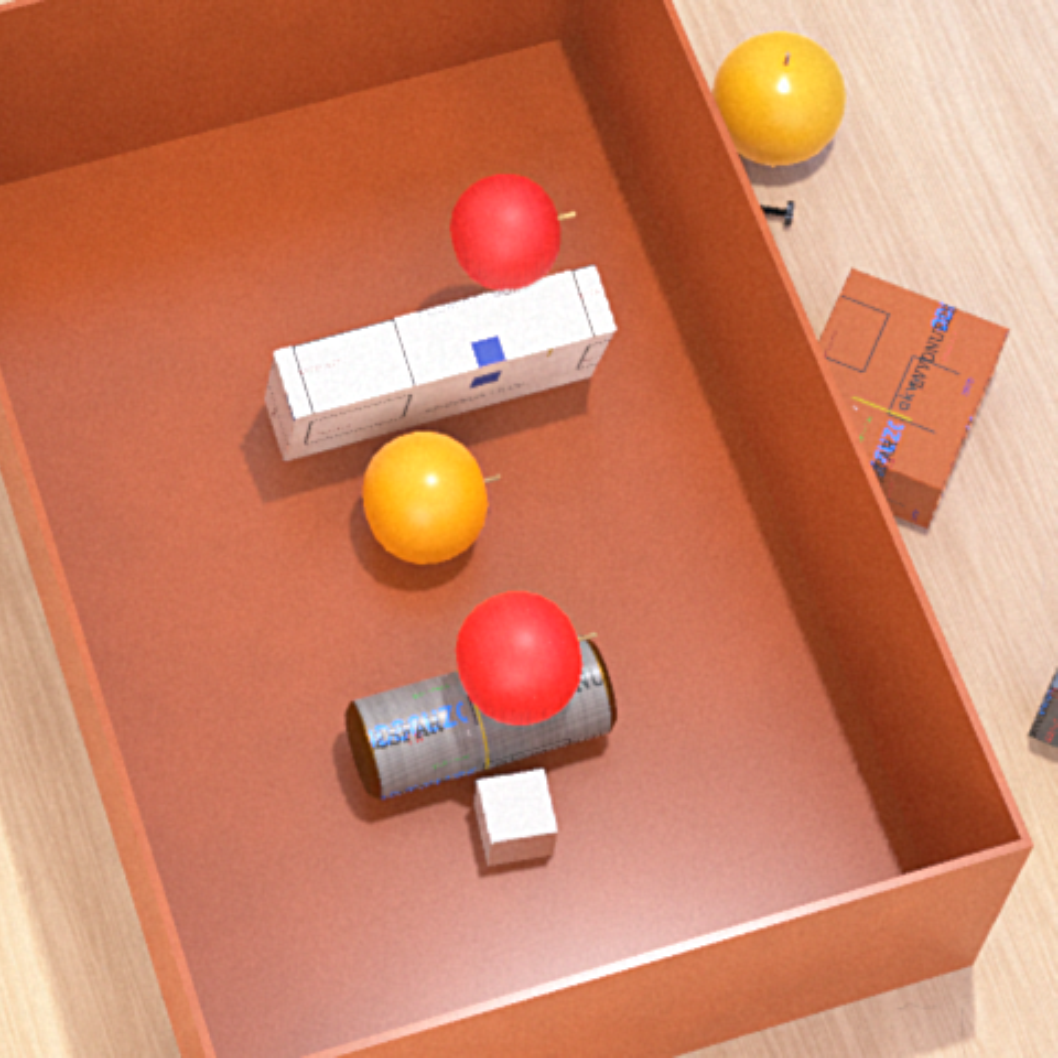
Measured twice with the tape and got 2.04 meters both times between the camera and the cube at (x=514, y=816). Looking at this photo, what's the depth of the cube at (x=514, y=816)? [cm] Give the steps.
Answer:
Depth = 204.0 cm (your figure)
Answer: 204.0 cm
